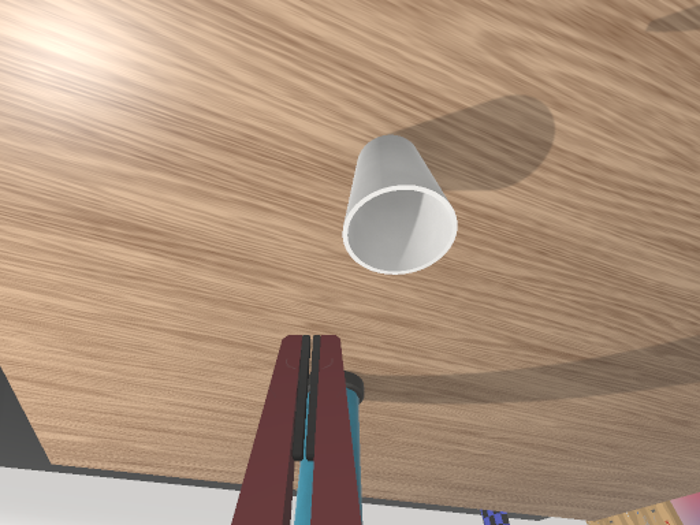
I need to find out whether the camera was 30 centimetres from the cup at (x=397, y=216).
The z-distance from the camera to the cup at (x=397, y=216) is 27 centimetres.
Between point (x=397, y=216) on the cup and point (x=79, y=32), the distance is 23 centimetres.
